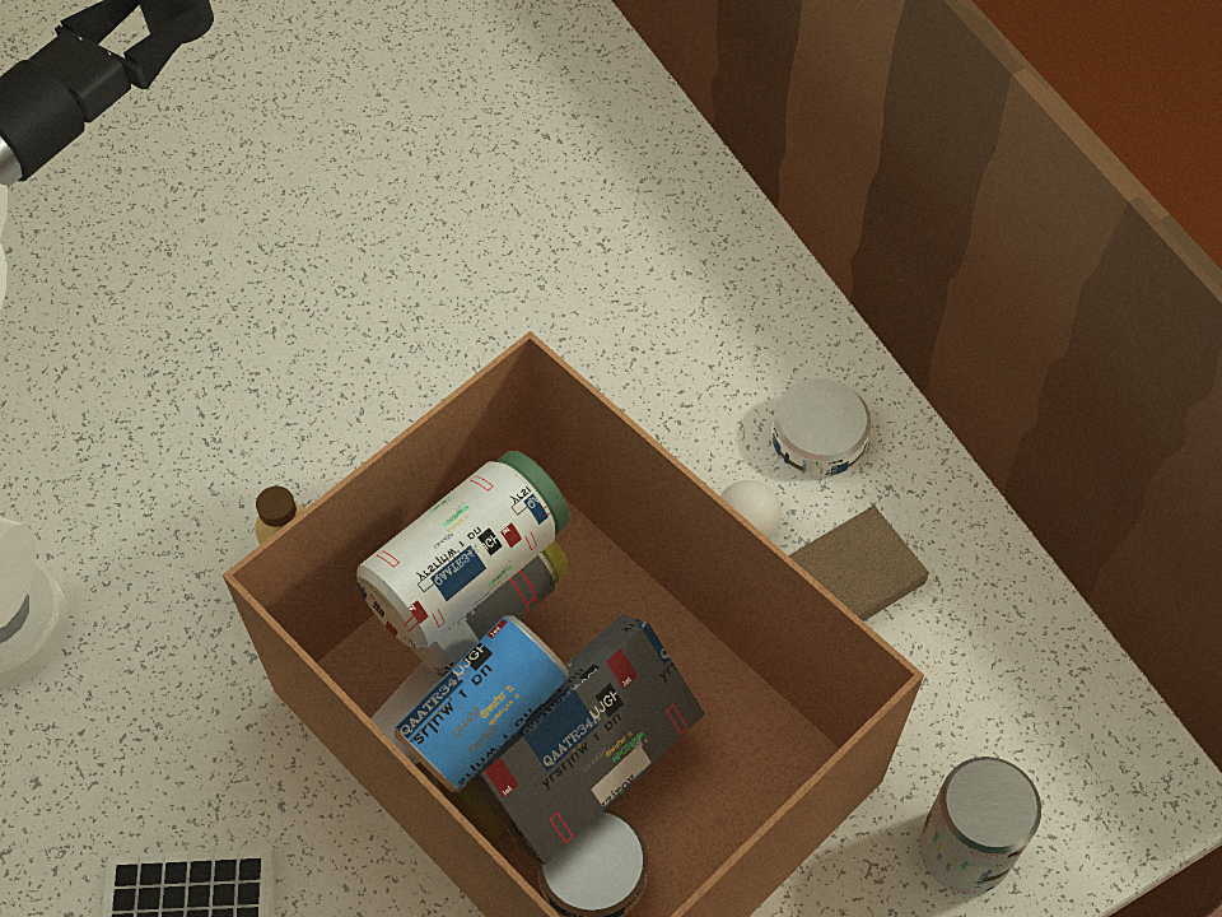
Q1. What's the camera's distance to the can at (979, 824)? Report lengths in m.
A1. Close to 1.26 m.

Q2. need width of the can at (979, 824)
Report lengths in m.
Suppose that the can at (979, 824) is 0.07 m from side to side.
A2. 0.07 m

